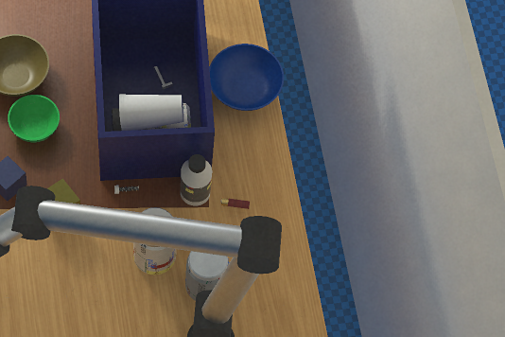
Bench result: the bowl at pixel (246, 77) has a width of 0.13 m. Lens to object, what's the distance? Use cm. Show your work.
True size = 13.0 cm (as stated)
Endpoints: (210, 77), (283, 77)
Size in pixels = 283 - 210 = 73 px
Focal length ≈ 1890 px
Depth = focal length × true size / size in pixels = 1890 × 13.0 / 73 = 336.6 cm
